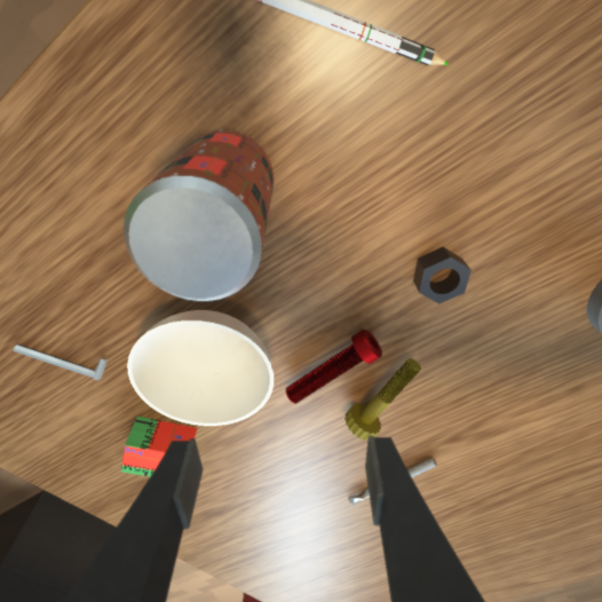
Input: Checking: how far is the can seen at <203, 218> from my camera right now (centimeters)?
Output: 17.8 cm
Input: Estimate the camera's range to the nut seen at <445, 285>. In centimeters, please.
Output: 33 cm
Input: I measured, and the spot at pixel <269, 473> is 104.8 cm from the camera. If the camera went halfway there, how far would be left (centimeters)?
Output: 52.4 cm
